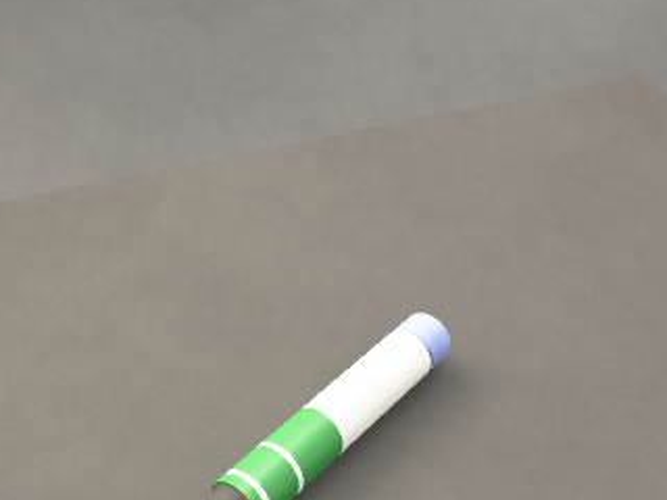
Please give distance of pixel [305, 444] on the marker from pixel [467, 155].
13 cm
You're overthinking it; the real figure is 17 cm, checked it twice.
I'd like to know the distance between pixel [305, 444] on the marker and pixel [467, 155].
17 cm
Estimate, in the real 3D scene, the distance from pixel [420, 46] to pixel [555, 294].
16.1 cm
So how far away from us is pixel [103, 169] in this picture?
33.2 cm
